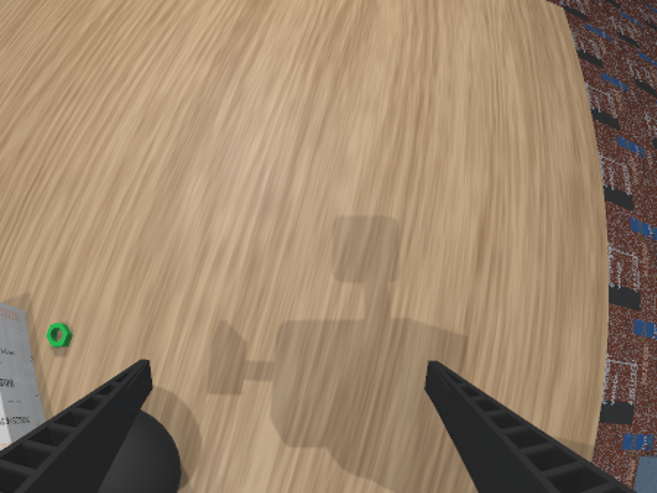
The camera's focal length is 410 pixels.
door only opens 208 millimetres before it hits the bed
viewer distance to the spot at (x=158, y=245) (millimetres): 269
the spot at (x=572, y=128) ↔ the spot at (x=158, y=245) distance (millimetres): 391
